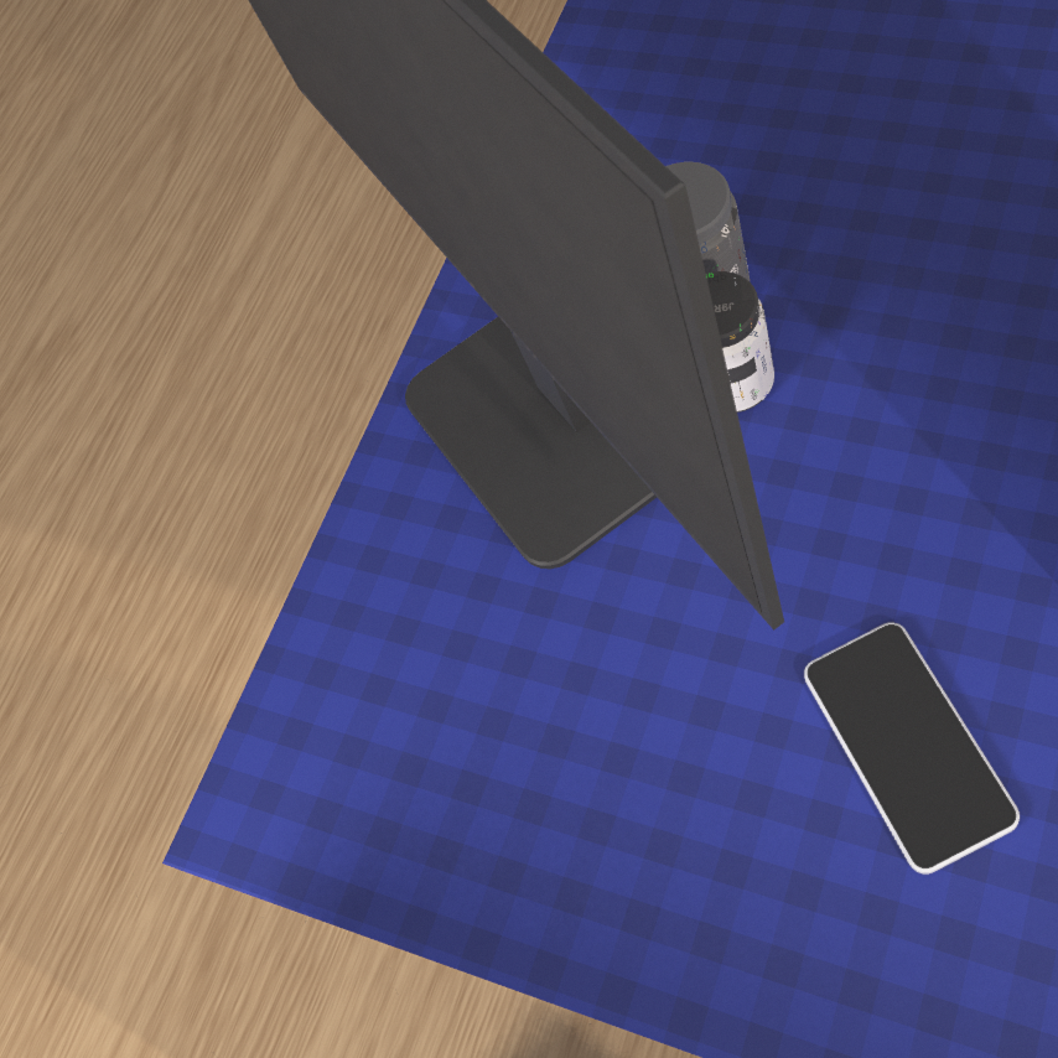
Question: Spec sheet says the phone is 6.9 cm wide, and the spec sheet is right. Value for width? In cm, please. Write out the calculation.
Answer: True size = 6.9 cm (as stated)
There's nothing to calculate: the width is 6.9 cm.
